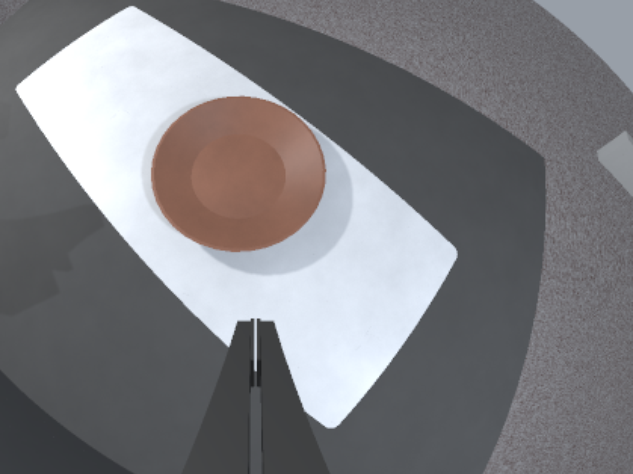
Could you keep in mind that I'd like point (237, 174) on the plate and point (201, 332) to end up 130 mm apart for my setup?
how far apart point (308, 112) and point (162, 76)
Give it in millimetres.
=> About 184 mm apart.
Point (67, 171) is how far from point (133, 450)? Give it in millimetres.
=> That's roughly 293 mm.
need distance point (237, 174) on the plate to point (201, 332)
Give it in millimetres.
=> They're about 153 mm apart.
